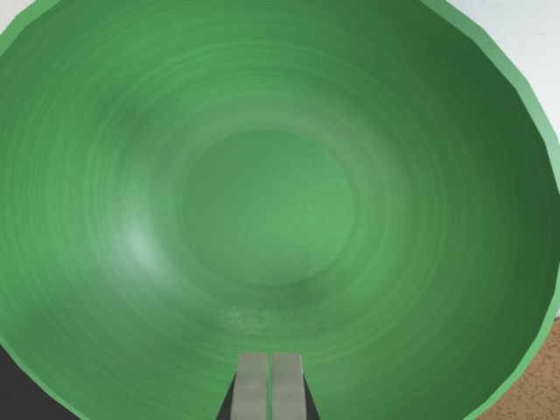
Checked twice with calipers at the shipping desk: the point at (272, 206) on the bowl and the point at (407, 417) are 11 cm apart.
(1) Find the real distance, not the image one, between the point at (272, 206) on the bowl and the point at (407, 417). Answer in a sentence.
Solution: The answer is 11 cm.
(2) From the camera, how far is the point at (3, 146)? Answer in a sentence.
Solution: It's 13.1 cm away.
